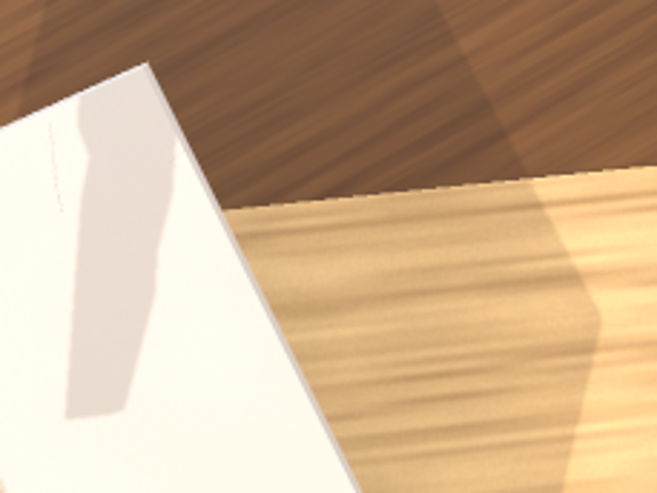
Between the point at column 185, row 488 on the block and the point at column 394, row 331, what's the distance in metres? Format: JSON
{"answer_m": 0.073}

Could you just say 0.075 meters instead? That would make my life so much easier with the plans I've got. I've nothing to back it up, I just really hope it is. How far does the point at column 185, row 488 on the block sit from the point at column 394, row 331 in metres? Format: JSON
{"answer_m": 0.073}

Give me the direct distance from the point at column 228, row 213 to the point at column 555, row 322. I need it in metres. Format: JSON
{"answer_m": 0.061}

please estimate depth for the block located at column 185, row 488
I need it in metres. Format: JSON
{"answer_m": 0.174}

